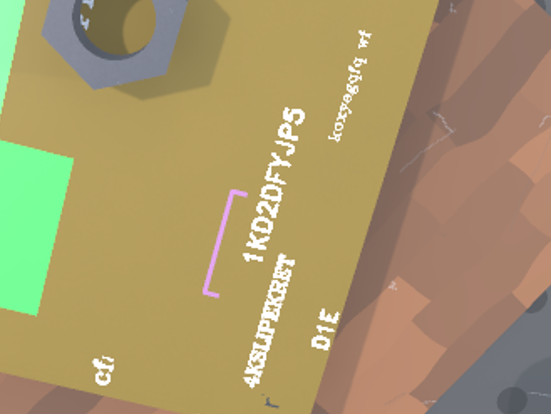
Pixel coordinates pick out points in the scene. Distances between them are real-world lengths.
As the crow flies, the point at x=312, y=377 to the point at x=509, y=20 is 3.7 inches.
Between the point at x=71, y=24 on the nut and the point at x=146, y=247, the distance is 2.1 inches.
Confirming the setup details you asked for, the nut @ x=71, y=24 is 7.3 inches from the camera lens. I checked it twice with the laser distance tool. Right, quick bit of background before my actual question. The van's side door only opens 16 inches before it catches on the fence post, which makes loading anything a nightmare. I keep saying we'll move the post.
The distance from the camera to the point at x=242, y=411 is 8.8 inches.
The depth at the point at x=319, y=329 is 8.6 inches.
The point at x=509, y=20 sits 8.7 inches from the camera.
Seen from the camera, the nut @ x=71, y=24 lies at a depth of 7.3 inches.
